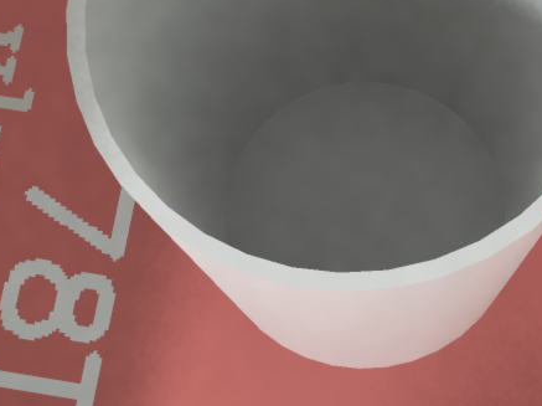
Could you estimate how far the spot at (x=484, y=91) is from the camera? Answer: 43.9 cm
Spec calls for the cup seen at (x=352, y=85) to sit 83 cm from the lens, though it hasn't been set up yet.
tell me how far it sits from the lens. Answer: 46.1 cm
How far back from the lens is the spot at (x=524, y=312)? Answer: 44.9 cm
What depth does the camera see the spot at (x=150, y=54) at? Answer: 39.2 cm
